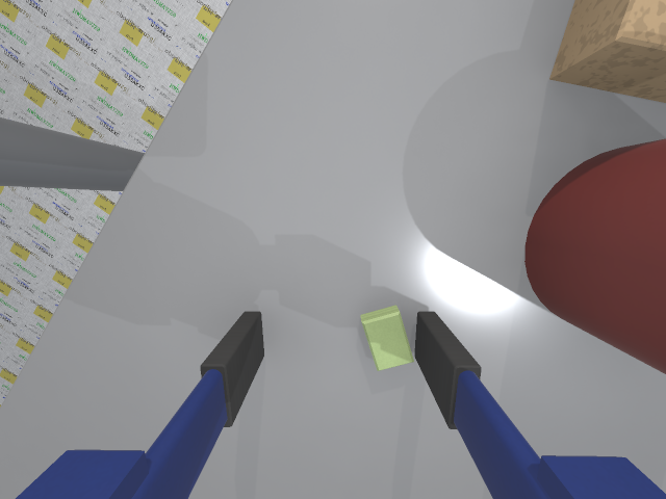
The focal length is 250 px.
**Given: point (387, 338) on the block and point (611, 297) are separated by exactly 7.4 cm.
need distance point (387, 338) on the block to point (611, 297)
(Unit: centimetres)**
7.4 cm

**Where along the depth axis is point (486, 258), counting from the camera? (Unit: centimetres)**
Around 11.2 cm

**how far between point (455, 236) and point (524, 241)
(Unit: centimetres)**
Around 3 cm

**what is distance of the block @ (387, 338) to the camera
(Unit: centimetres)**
Around 11.1 cm

